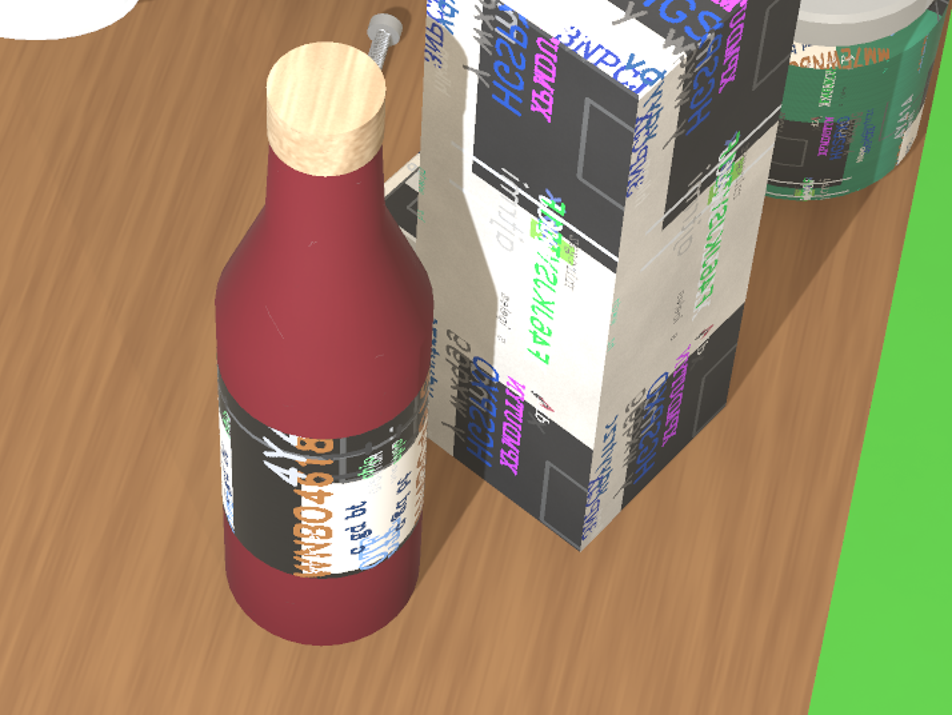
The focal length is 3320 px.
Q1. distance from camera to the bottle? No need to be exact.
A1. 89 cm.

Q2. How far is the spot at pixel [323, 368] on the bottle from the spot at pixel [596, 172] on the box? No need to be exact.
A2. 9 cm.

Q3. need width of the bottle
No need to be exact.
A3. 6 cm.

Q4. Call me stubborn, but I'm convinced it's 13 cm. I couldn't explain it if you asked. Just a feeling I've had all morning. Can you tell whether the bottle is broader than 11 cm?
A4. No.

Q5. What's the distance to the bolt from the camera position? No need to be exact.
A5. 113 cm.

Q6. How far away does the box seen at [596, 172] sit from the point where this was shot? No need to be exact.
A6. 88 cm.

